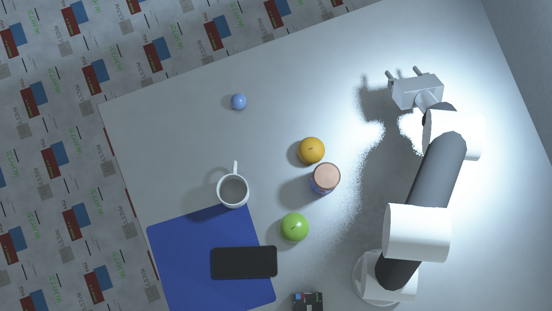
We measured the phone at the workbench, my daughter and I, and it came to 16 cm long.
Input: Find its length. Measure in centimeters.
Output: 16 cm
